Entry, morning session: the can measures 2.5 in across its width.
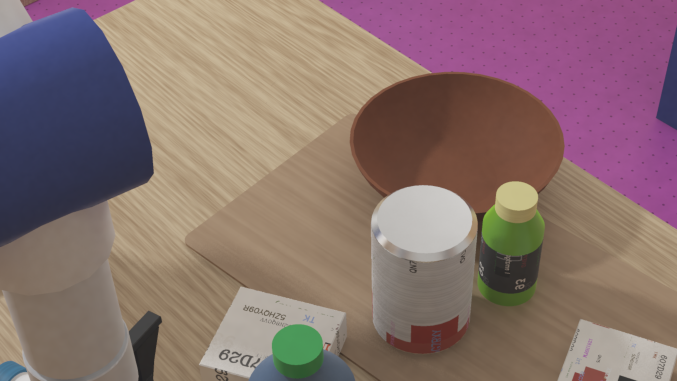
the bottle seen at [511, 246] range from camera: 28.2 in.
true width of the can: 2.5 in.
